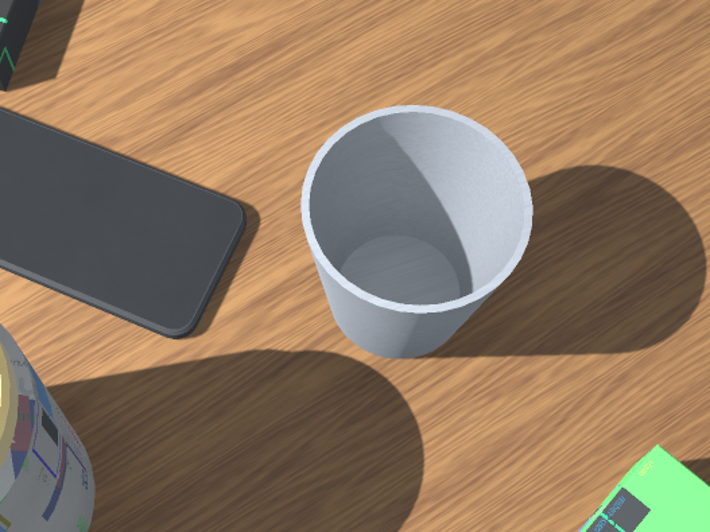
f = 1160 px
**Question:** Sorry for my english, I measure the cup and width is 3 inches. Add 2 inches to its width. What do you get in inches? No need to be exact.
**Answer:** 5 inches

